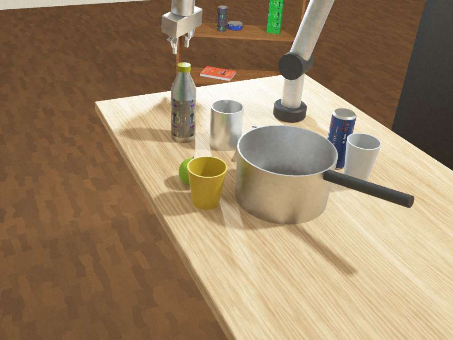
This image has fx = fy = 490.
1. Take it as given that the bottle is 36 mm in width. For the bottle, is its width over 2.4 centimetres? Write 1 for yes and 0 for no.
1
